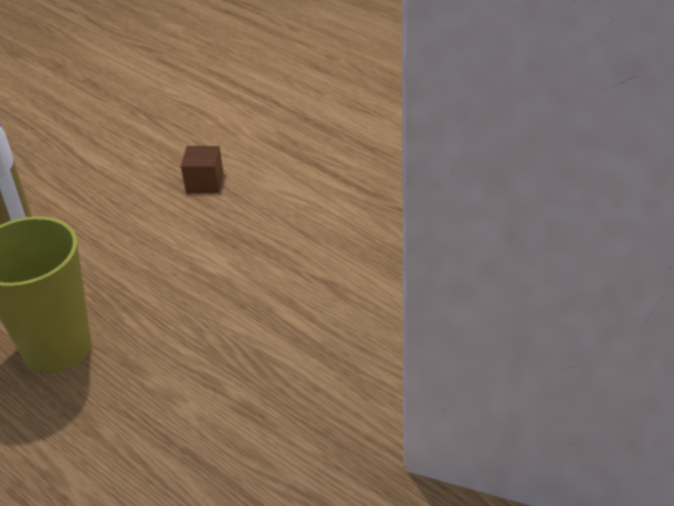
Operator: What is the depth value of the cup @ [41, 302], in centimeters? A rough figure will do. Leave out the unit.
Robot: 74
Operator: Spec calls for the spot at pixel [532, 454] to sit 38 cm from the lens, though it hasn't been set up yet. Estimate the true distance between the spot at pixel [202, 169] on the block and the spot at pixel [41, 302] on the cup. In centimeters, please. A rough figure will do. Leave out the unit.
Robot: 26
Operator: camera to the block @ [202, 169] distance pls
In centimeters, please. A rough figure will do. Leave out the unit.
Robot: 95
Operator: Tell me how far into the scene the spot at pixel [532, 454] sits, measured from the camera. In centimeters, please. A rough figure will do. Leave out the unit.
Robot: 65
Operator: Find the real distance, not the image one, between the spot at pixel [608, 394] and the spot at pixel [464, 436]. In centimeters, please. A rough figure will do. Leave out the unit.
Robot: 11
